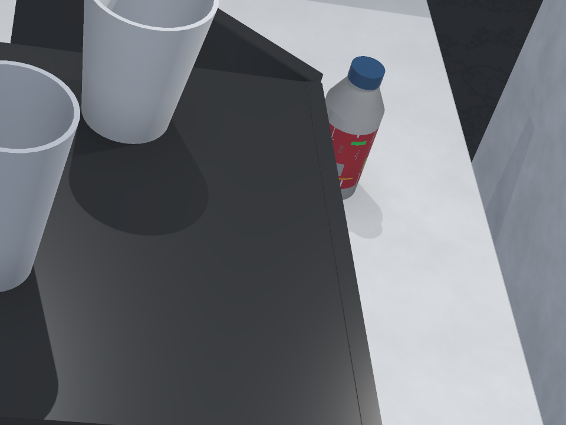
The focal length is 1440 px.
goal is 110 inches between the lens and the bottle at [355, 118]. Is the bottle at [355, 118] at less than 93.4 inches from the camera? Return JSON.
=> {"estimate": true}
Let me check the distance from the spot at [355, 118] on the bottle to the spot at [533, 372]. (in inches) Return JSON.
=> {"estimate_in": 18.8}
